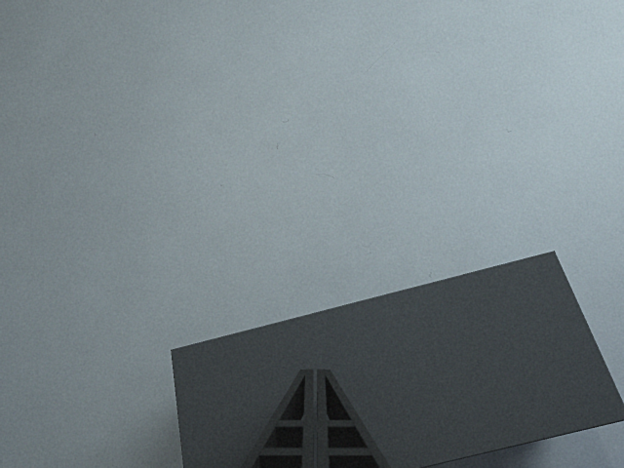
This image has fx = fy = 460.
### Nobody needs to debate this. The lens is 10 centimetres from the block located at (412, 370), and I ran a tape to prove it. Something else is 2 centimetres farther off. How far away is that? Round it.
12 centimetres

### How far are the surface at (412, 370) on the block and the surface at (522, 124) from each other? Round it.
Approx. 11 centimetres

